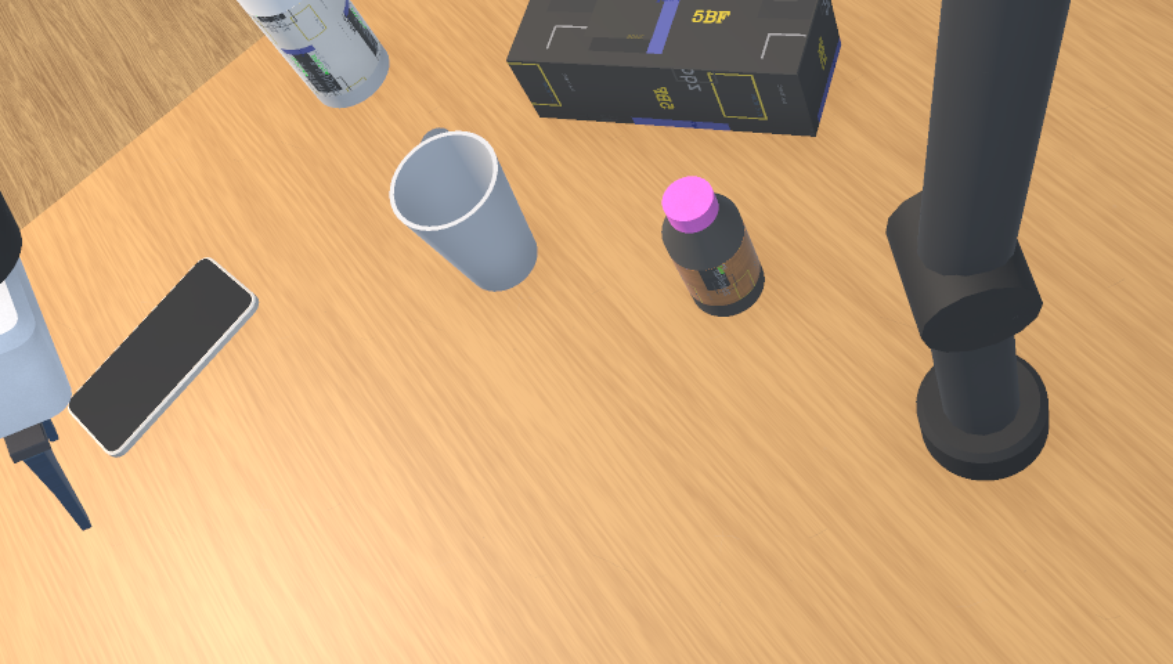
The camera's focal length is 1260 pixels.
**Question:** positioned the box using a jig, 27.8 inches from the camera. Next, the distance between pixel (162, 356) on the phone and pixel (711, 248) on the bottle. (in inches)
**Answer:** It comes to 14.8 inches.

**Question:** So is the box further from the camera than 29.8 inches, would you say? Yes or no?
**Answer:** no

